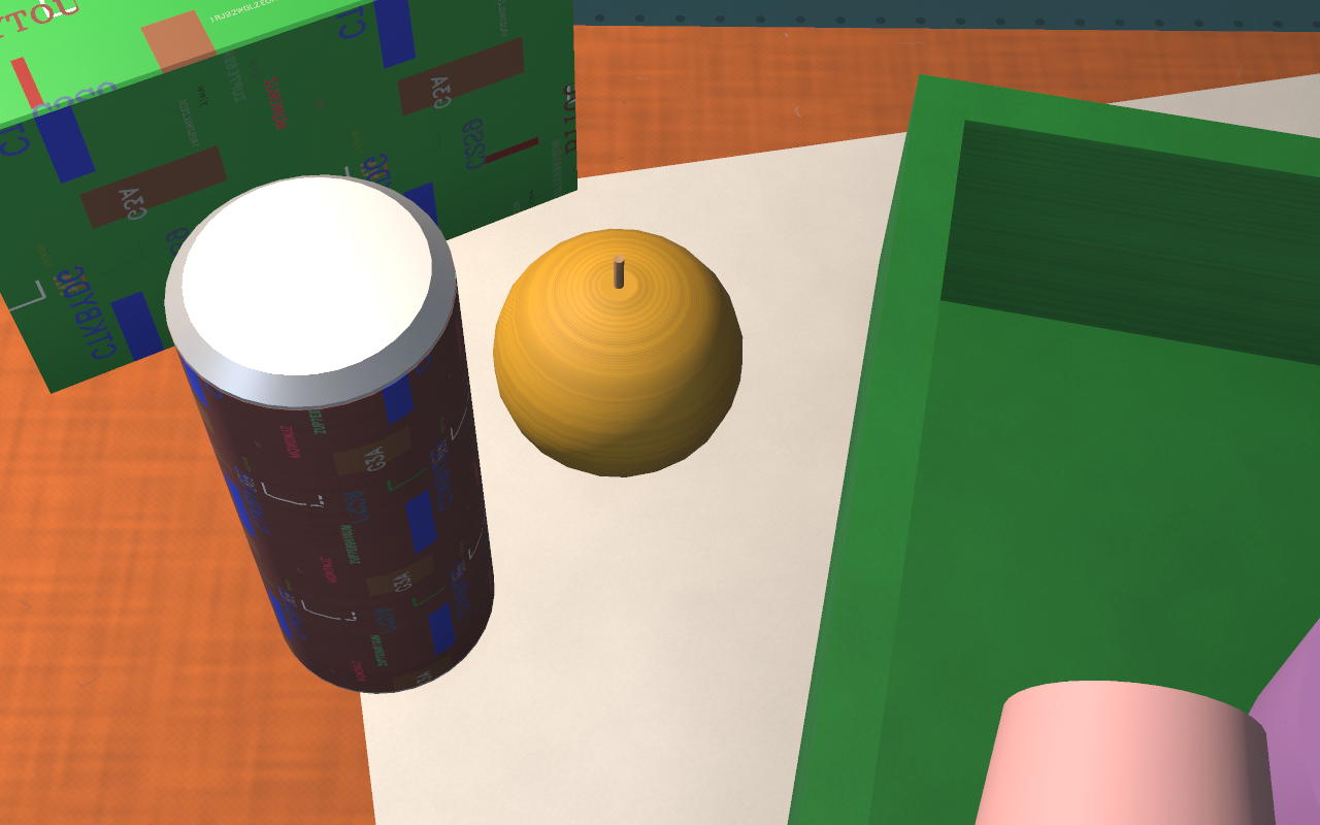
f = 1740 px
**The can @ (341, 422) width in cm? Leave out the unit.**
5.1

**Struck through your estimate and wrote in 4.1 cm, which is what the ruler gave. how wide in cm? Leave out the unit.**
4.1

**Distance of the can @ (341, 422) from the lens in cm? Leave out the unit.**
25

